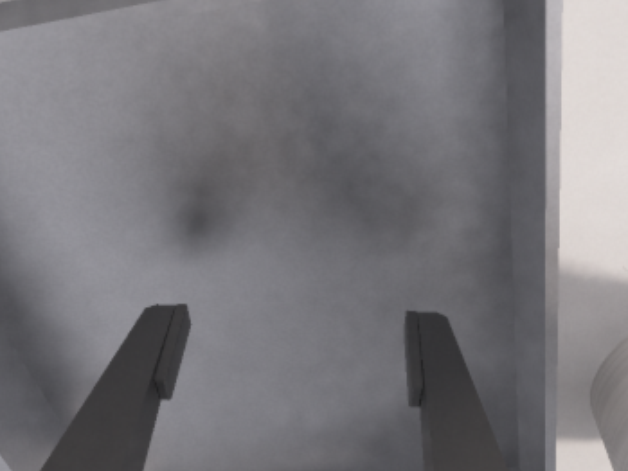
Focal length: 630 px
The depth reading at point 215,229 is 145 millimeters.
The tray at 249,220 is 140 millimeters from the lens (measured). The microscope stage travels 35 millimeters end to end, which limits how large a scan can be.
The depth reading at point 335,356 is 164 millimeters.
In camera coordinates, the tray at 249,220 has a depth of 140 millimeters.
